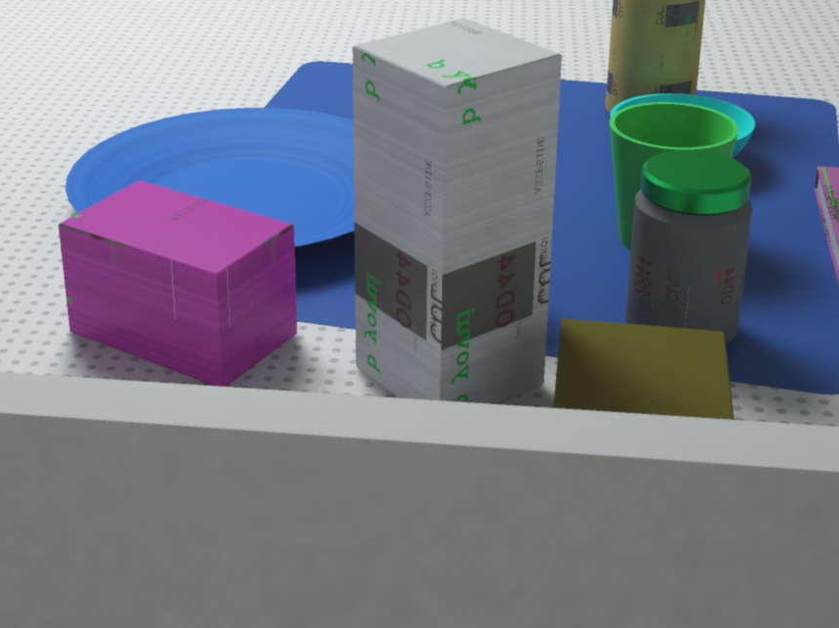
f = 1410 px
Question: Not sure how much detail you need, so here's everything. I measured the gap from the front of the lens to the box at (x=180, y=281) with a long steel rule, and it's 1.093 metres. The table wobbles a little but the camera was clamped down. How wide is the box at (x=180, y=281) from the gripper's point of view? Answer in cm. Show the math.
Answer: Distance = 109.3 cm, as given
Edge pixels: (153, 362), (201, 198)
Span in the image = √((201 − 153)² + (362 − 198)²) = 171 px
Actual span = distance × span in the image ÷ focal length = 109.3 × 171 ÷ 1410 = 13.3 cm
